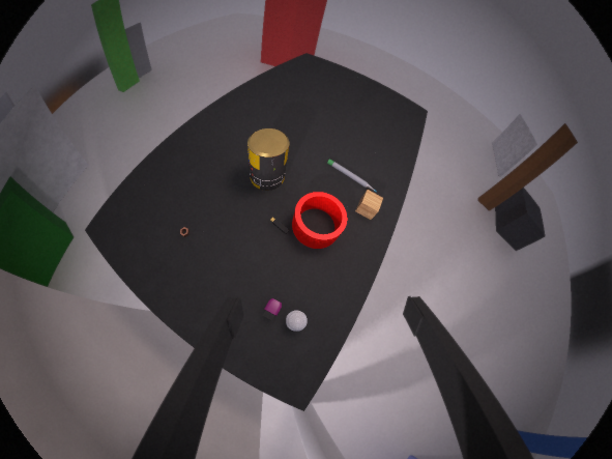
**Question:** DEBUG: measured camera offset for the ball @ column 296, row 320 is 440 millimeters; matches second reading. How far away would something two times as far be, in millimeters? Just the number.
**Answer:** 880

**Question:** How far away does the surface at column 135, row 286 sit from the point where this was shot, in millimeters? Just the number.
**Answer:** 437

